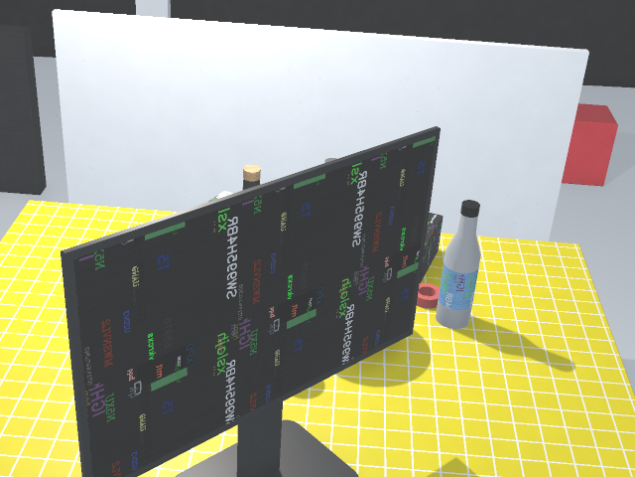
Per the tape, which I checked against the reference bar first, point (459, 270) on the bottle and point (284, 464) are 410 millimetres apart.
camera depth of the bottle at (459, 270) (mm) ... 1357
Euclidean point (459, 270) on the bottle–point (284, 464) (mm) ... 410
